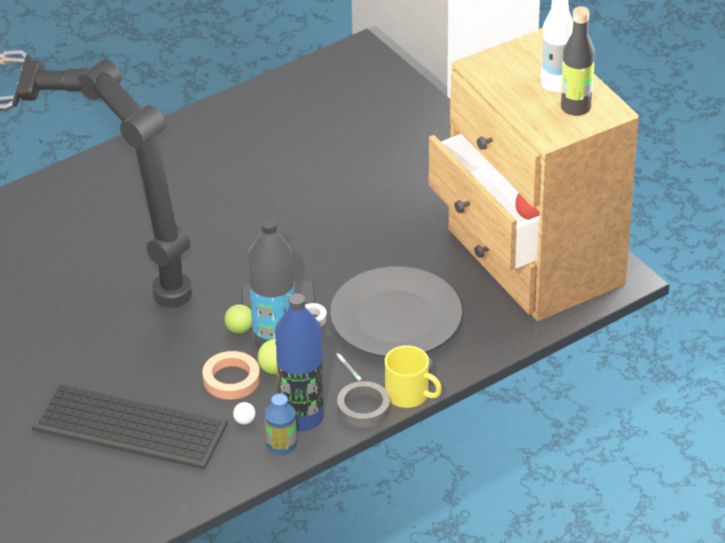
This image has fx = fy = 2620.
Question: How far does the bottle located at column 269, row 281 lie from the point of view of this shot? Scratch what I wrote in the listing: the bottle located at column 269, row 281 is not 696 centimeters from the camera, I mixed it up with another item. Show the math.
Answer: True size ≈ 8.5 cm
Opposite edges: (250, 284), (293, 282)
Size in pixels = √((293 - 250)² + (284 - 282)²) = 43 px
Depth = focal length × true size / size in pixels = 2620 × 8.5 / 43 = 517.9 cm
